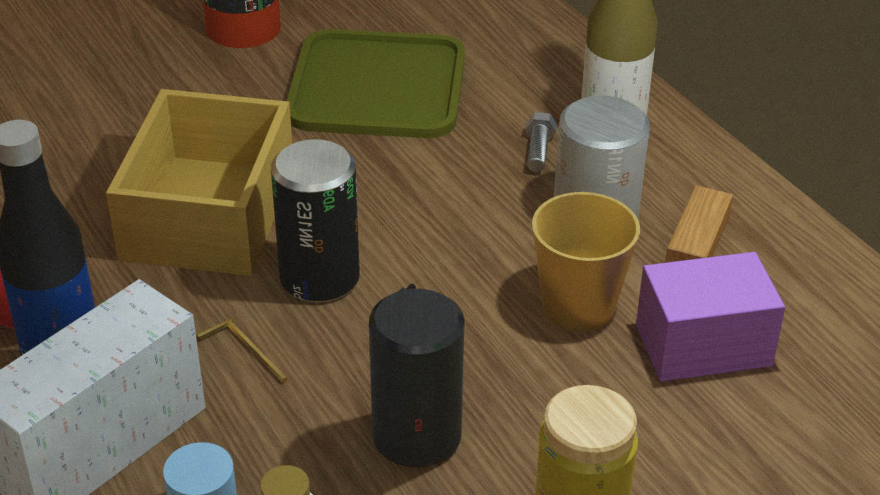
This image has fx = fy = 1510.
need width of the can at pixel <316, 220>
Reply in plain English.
64 millimetres, roughly.
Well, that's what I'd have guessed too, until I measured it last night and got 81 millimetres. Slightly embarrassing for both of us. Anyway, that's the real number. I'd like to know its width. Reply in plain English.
Using the given value, 81 millimetres.
